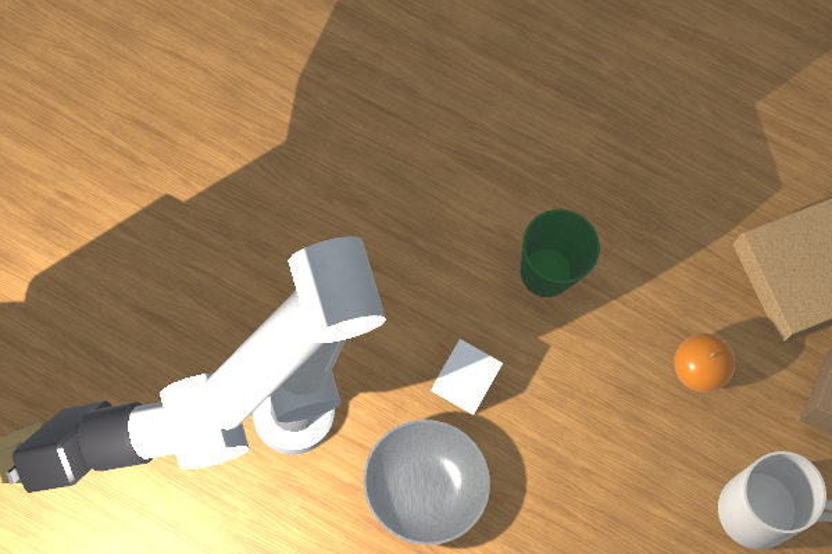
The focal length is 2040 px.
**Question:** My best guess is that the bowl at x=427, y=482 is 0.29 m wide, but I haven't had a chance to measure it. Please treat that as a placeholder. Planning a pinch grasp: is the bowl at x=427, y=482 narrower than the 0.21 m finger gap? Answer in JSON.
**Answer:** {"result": true}

